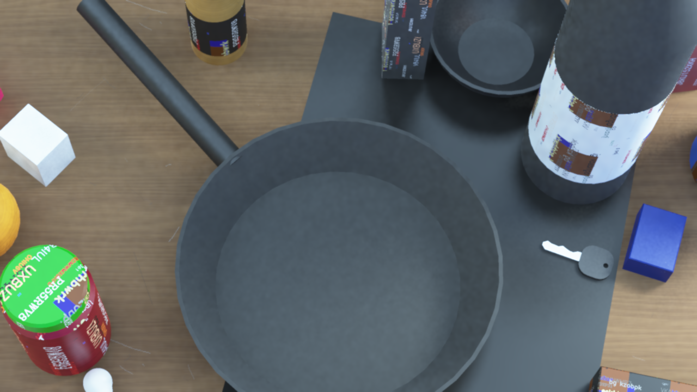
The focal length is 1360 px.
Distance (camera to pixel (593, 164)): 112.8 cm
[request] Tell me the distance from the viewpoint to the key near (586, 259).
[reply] approximately 117.9 cm
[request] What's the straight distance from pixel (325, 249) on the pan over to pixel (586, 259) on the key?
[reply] approximately 22.6 cm
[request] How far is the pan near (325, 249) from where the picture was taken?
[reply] approximately 117.4 cm
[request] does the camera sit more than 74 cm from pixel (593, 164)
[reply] yes
